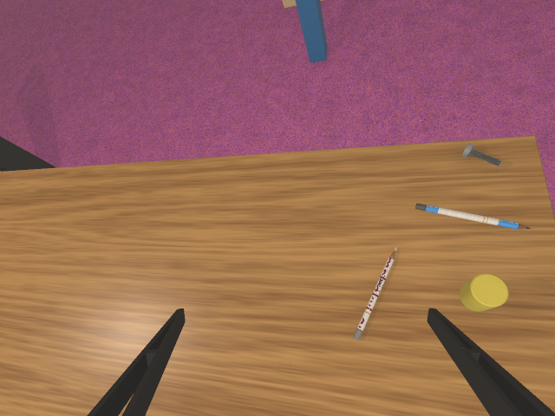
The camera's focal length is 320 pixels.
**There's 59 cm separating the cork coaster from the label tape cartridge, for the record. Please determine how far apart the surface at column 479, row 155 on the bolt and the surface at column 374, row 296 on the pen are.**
23.7 cm

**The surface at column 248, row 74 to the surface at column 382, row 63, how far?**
71.5 cm

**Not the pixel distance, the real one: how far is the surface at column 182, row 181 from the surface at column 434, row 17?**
164 cm

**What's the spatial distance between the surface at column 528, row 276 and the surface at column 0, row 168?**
211 cm

